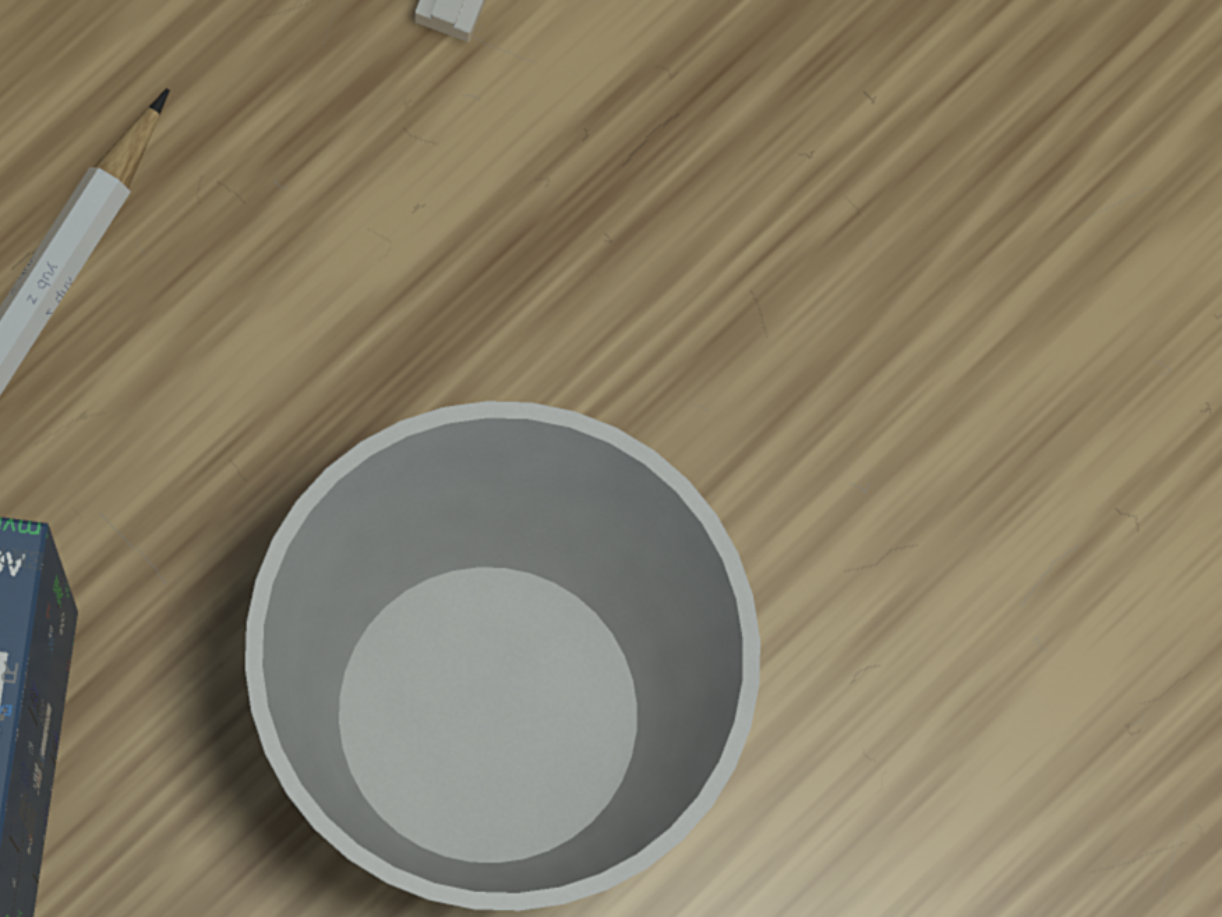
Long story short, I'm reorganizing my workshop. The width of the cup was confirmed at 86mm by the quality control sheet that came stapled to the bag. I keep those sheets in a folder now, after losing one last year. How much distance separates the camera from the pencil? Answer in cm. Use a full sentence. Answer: In camera coordinates, the pencil has a depth of 81.2 centimeters.
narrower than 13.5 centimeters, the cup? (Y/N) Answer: Y
